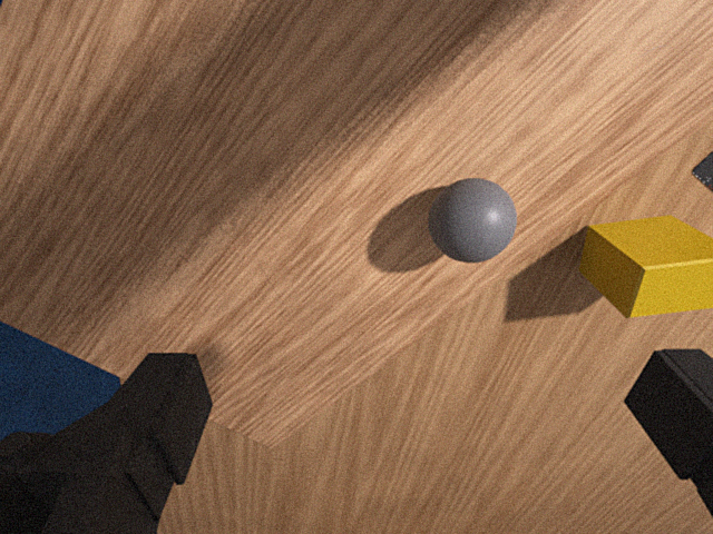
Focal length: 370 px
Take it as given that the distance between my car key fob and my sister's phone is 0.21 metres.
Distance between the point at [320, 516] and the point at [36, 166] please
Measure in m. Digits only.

0.426

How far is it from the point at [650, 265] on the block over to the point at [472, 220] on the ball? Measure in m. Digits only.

0.099

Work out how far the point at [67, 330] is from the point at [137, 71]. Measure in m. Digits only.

0.193

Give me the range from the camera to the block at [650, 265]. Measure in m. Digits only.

0.194

